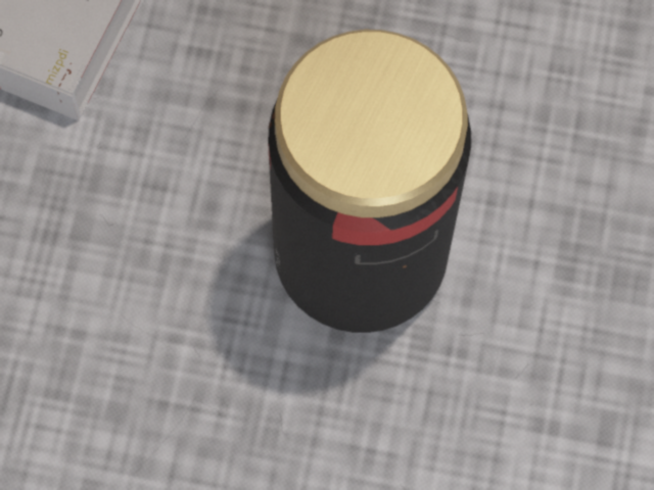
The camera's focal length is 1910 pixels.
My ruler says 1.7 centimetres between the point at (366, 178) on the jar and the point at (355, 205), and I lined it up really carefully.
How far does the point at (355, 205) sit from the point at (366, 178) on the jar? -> 1.7 centimetres
